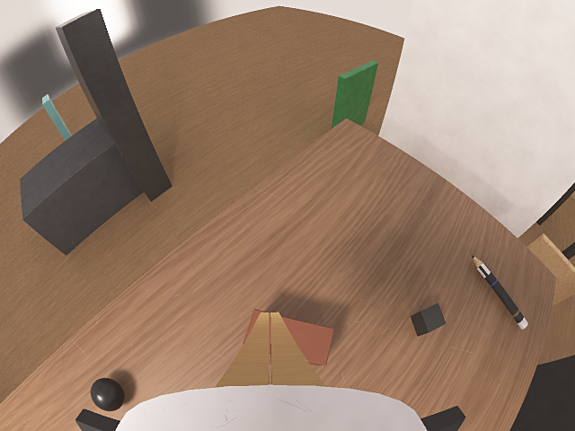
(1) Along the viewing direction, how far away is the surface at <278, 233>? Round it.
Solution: About 13 inches.
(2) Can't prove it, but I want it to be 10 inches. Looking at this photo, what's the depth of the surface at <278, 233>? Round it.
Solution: It's about 13 inches away.
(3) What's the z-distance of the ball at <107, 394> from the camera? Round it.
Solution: It's about 7 inches away.
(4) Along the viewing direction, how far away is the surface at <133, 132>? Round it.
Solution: It's about 41 inches away.
